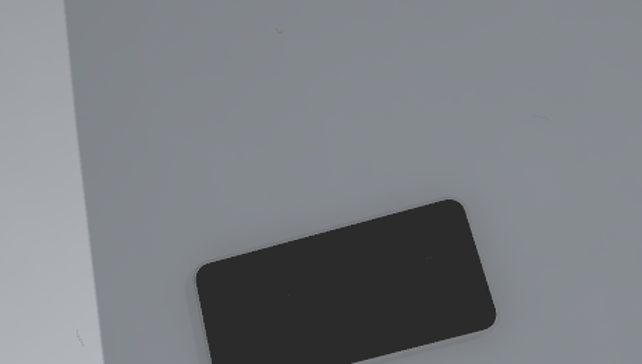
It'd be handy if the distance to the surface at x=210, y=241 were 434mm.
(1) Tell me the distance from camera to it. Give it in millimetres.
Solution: I'd say 341mm.
